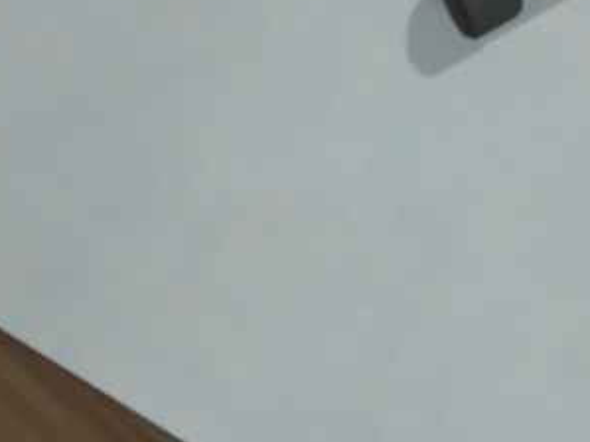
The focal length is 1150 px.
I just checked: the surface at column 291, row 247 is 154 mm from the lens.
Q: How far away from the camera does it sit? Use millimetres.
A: 154
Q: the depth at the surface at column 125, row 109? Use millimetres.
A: 148
